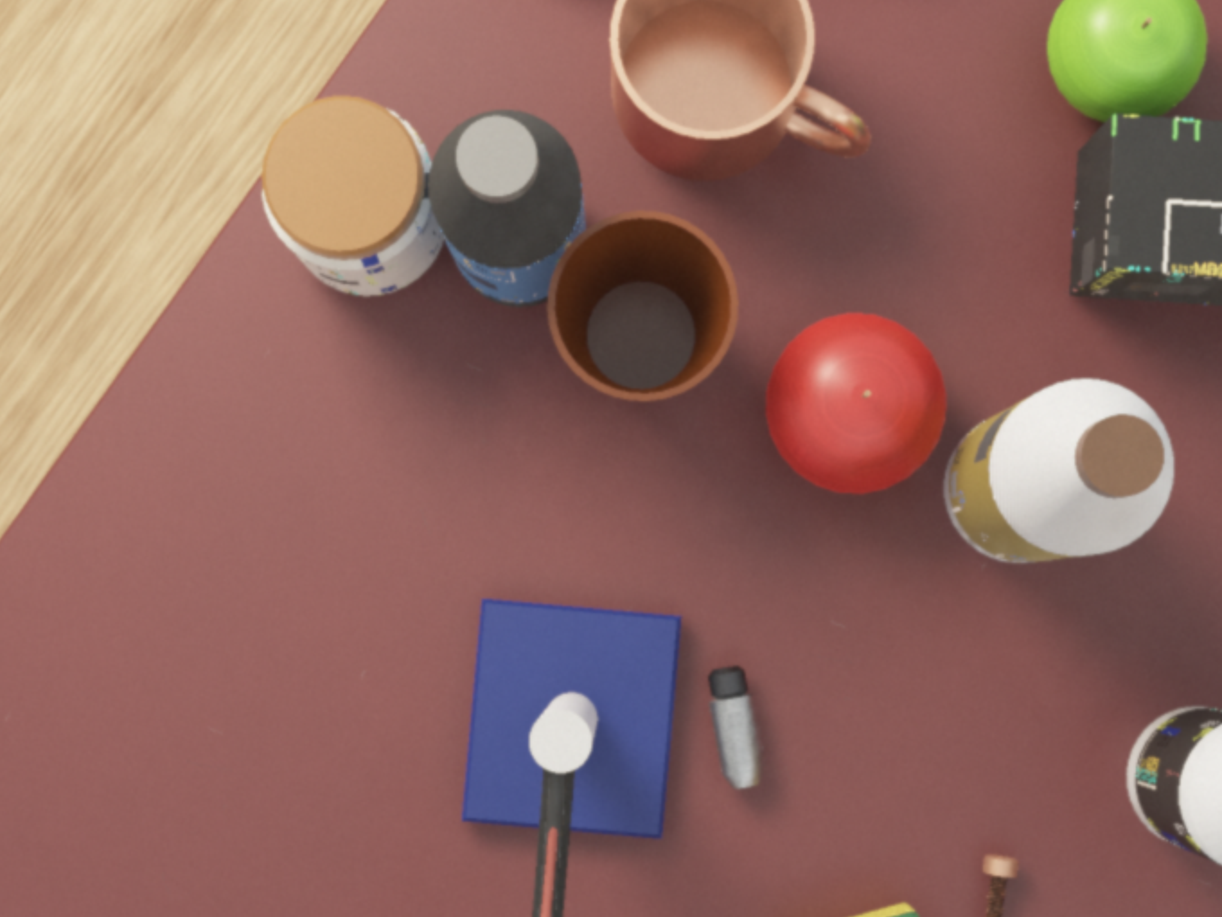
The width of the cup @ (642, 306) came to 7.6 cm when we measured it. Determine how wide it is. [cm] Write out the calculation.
Actual size ~ 7.6 cm, as given
Answer: 7.6 cm
